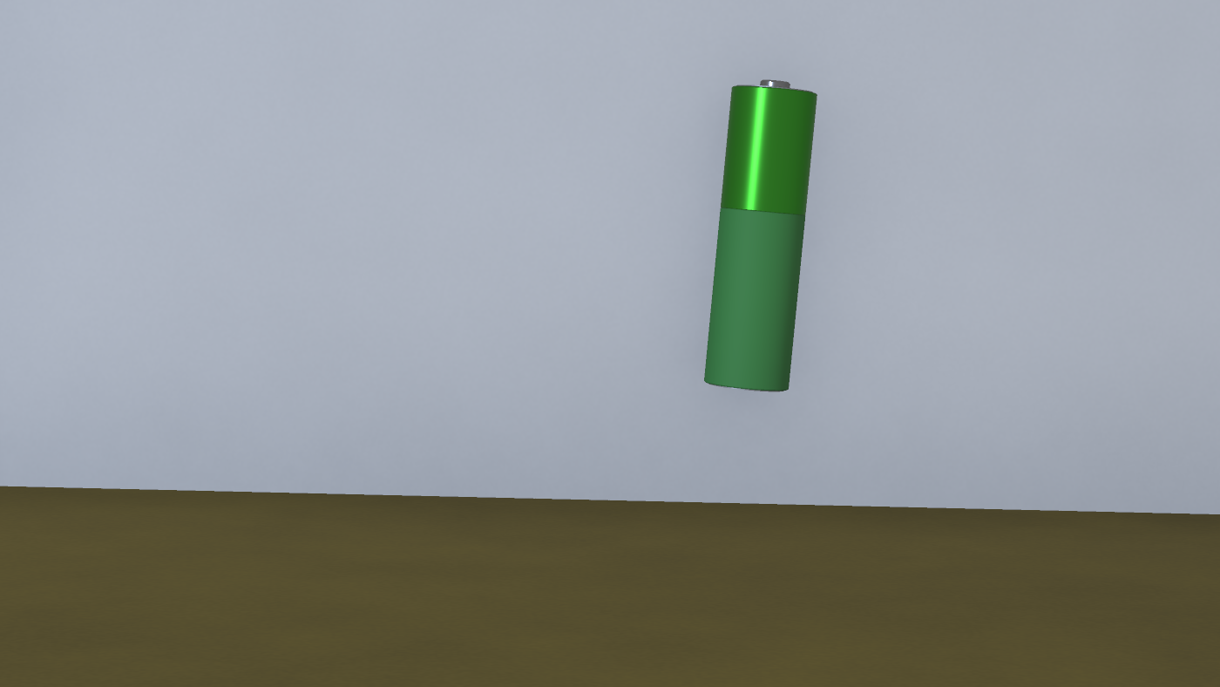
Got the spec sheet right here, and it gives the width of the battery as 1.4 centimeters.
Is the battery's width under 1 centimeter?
no

